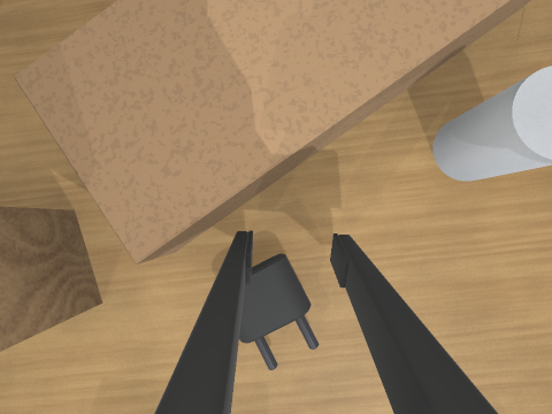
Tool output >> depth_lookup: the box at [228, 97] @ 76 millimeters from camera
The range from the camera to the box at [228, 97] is 76 millimeters.
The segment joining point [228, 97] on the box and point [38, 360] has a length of 119 millimeters.
